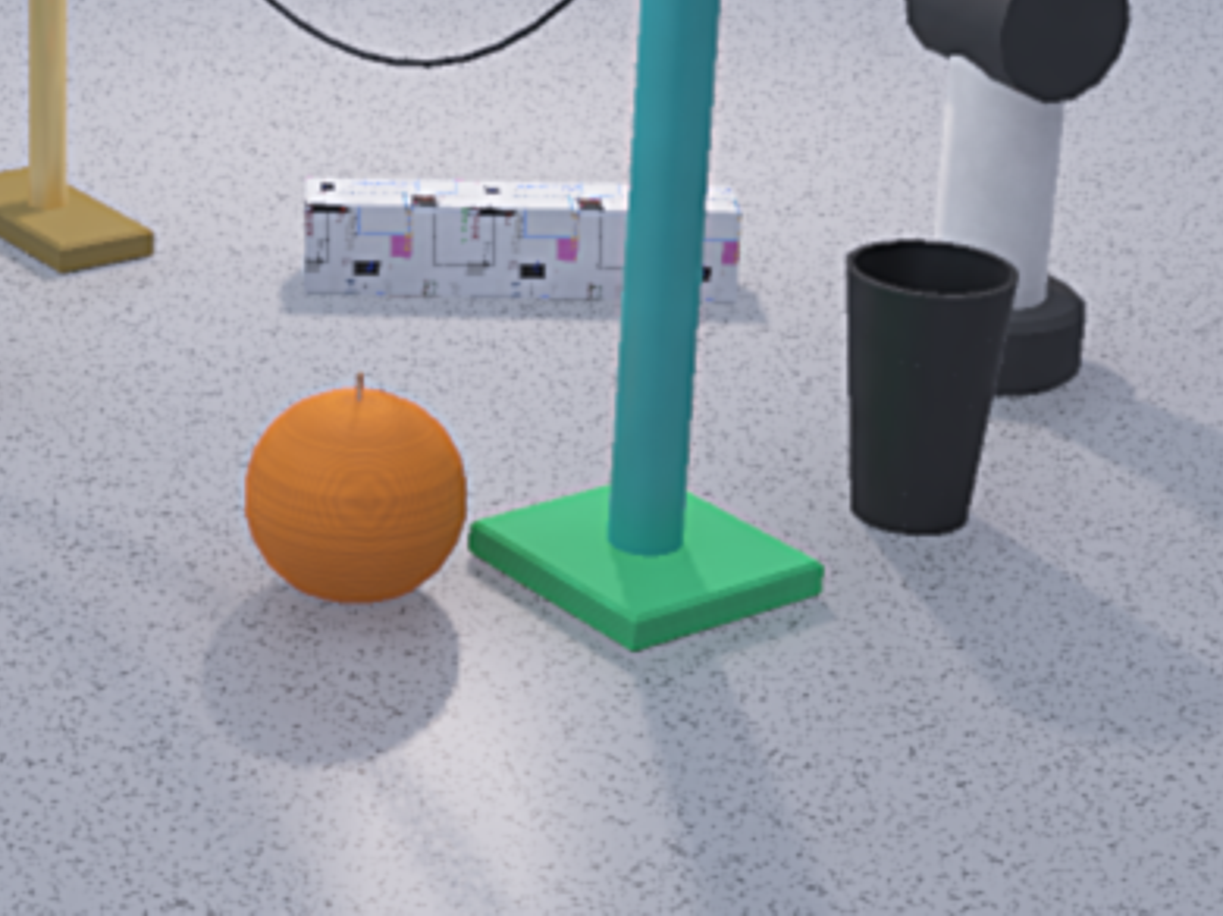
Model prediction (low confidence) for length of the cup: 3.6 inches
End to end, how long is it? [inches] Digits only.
4.5
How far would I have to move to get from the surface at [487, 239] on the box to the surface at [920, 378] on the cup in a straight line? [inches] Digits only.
11.9
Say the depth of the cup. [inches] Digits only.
46.5
